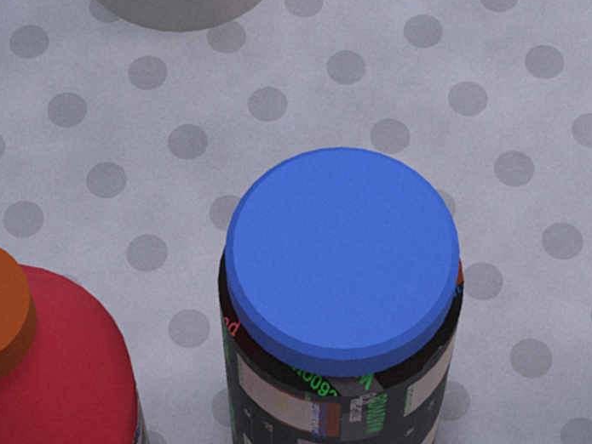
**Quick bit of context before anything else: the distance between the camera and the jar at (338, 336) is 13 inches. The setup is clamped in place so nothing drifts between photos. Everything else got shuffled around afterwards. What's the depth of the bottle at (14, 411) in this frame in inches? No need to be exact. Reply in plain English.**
It's 13 inches away.

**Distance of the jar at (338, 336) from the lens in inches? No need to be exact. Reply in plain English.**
The camera is 13 inches from the jar at (338, 336).

